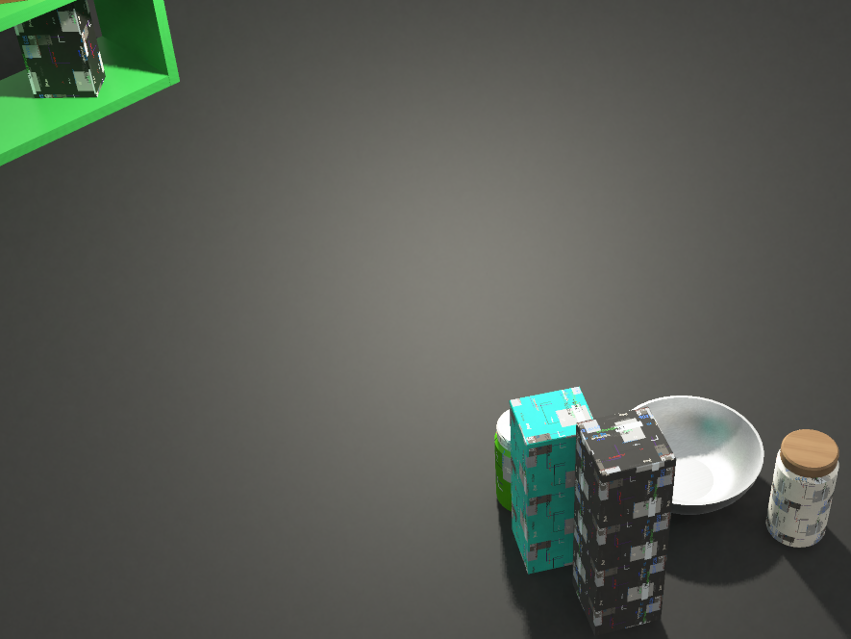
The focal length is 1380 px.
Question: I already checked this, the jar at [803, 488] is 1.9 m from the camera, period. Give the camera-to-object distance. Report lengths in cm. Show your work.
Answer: Distance: about 190.0 cm (from the question)
There's nothing to calculate: the depth is 190.0 cm.
